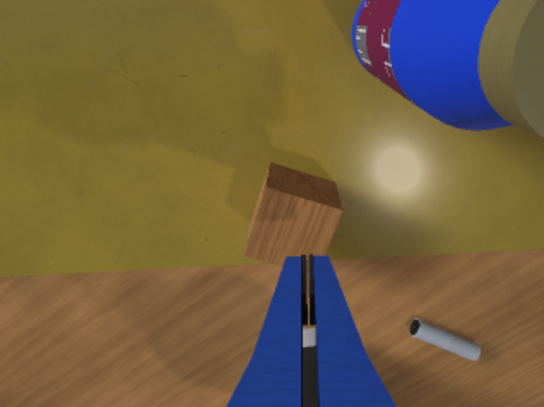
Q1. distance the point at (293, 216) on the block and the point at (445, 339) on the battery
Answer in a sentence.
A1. My estimate is 0.132 metres.

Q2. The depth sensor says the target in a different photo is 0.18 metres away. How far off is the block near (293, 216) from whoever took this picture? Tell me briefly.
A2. Approximately 0.188 metres.

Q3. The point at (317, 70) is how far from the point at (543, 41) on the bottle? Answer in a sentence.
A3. It comes to 0.143 metres.

